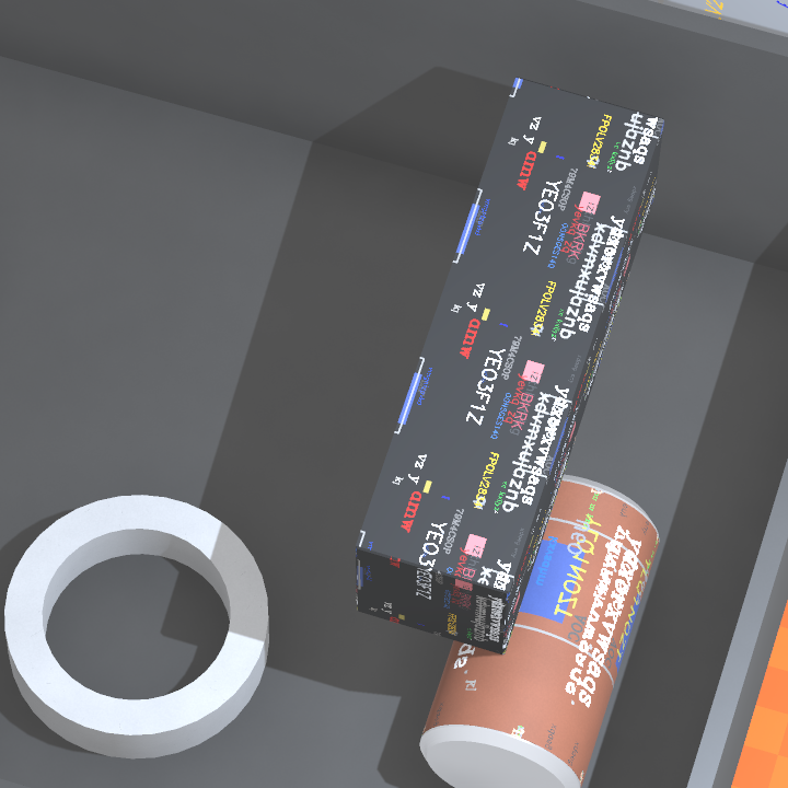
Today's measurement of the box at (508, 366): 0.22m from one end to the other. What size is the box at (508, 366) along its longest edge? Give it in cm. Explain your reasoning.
Physical size = 22.0 cm (given)
There's nothing to calculate: the length is 22.0 cm.
